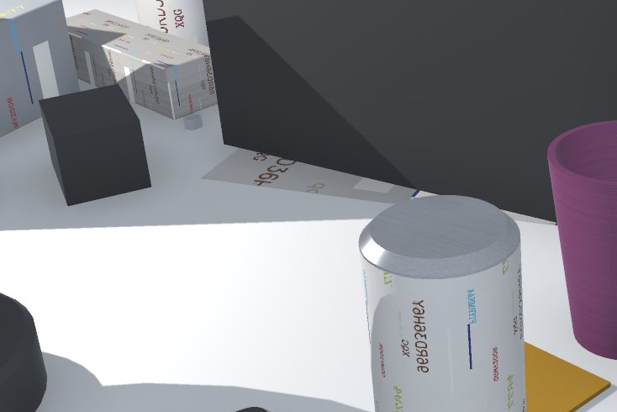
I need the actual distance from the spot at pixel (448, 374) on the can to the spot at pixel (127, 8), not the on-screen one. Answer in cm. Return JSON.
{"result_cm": 82.2}
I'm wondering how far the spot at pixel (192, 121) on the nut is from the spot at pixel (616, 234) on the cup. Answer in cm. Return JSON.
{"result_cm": 40.5}
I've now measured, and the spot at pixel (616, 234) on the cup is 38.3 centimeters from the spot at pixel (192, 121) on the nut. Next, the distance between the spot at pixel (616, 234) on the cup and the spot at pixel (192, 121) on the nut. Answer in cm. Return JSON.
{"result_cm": 38.3}
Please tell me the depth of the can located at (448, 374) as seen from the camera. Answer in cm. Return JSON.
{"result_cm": 36.9}
